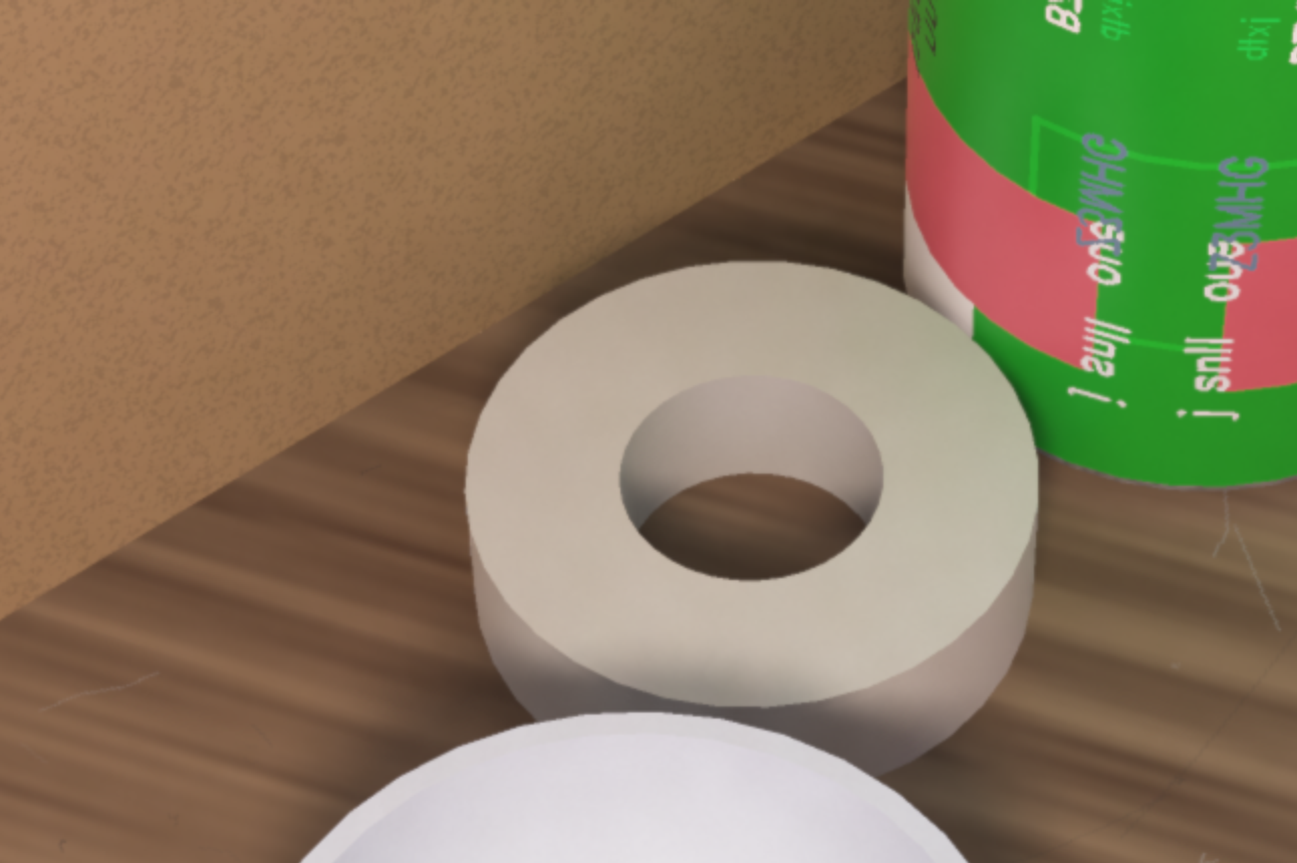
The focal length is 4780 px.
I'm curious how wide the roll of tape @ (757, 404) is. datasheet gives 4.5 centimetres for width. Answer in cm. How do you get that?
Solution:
Actual size = 4.5 cm (your figure)
Answer: 4.5 cm
